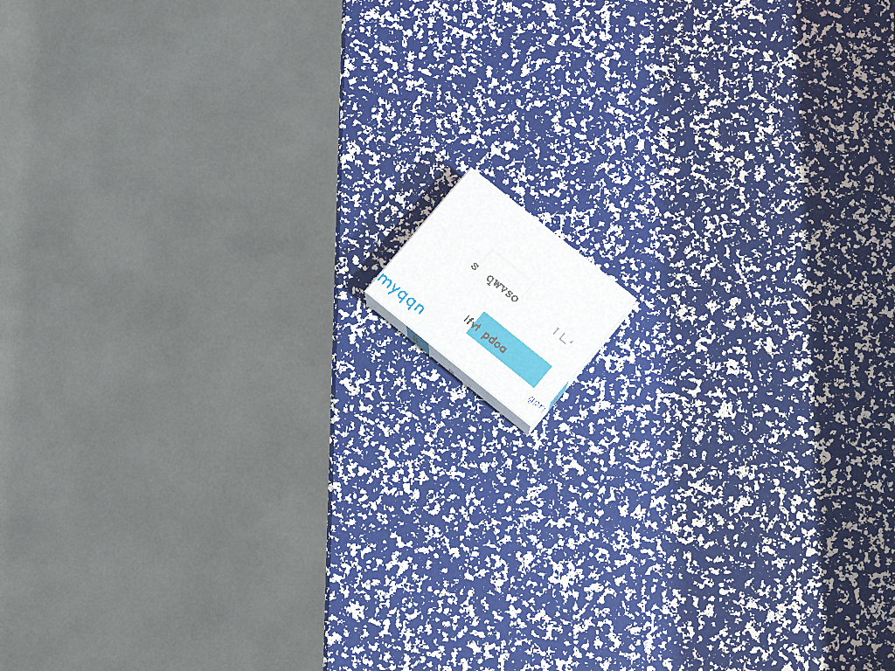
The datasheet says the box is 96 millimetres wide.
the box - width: 96 millimetres
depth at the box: 890 millimetres
